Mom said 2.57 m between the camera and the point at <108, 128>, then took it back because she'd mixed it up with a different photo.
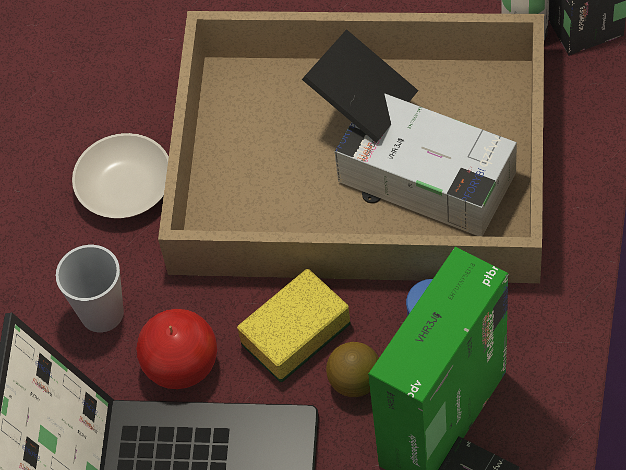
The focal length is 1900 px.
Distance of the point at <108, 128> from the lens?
2.16 m
